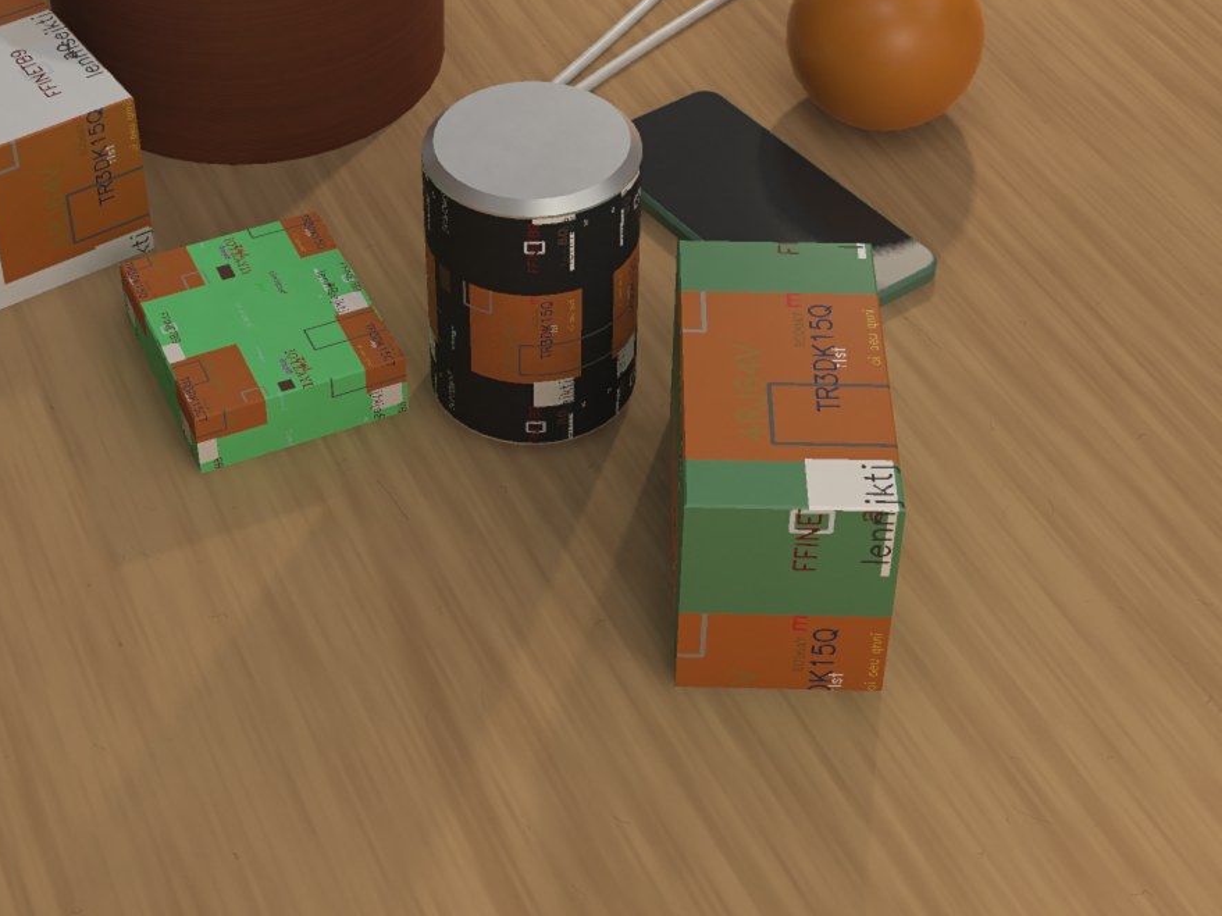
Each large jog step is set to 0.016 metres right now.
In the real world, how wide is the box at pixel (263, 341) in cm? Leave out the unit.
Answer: 8.1
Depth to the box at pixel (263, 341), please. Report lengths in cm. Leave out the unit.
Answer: 82.3
